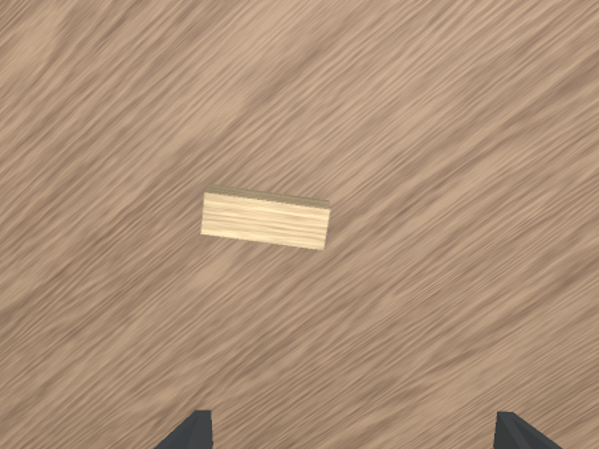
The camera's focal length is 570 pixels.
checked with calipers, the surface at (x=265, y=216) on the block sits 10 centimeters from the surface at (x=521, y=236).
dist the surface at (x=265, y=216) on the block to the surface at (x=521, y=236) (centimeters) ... 10
